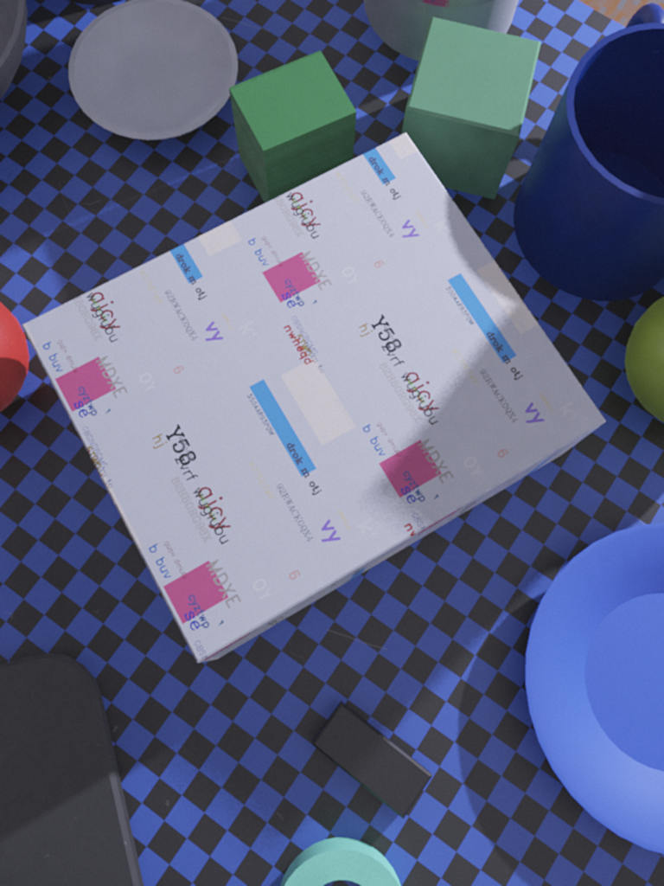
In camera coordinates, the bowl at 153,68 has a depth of 422 mm.
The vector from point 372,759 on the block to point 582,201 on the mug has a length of 260 mm.
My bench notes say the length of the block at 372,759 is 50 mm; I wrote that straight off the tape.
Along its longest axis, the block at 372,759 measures 50 mm.
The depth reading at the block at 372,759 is 329 mm.
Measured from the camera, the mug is 335 mm away.
